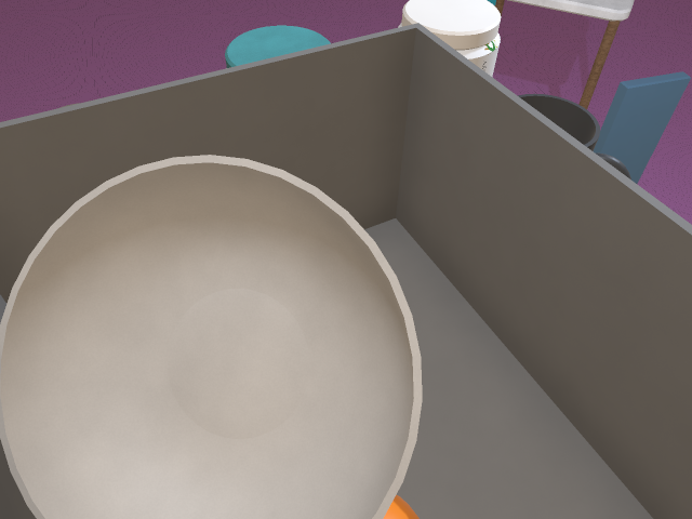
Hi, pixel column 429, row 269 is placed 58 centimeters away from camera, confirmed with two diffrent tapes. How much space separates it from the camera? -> 58 centimeters.
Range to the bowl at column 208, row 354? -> About 33.9 centimeters.
